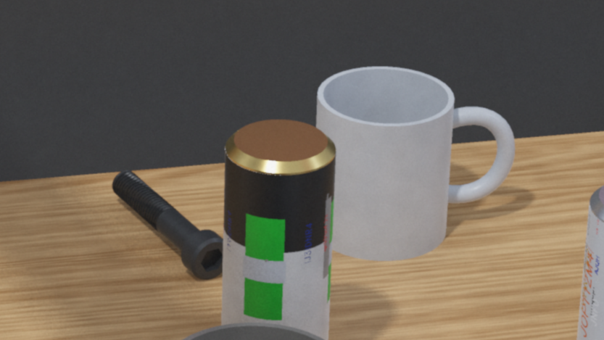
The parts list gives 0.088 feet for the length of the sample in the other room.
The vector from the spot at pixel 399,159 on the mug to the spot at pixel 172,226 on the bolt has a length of 0.4 feet.
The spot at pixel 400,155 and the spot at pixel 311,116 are 0.9 feet apart.
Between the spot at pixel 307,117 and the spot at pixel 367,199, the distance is 0.9 feet.
